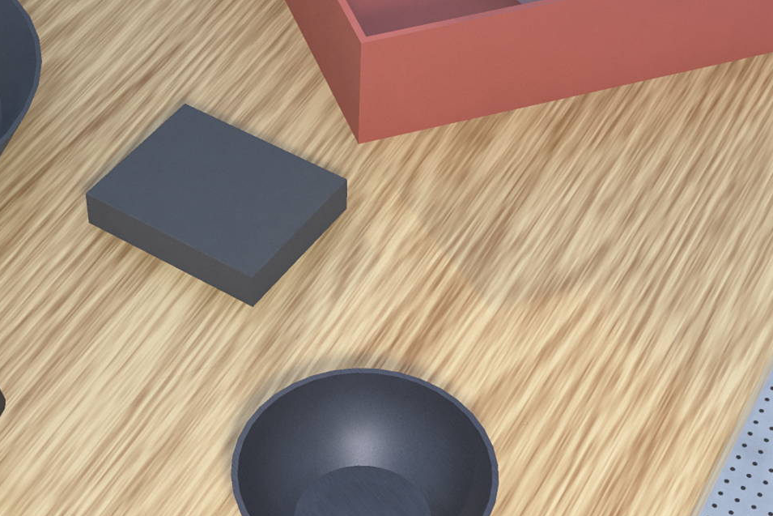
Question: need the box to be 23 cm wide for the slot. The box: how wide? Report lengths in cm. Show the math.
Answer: Distance from the camera ~ 102.9 cm
Endpoints: (128, 155), (309, 248)
Span in the image = sqrt((309 - 128)**2 + (248 - 155)**2) = 203 px
Focal length ~ 1880 px
Actual span = distance from the camera * span in the image / focal length = 102.9 * 203 / 1880 = 11.1 cm
